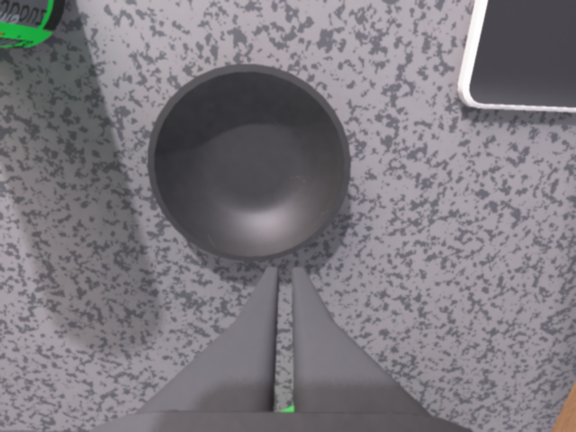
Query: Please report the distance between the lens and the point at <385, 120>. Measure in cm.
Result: 18 centimetres
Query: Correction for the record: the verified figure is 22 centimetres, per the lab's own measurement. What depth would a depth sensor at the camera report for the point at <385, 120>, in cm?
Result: 22 centimetres
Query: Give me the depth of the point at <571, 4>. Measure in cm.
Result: 19 centimetres
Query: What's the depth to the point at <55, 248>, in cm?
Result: 24 centimetres
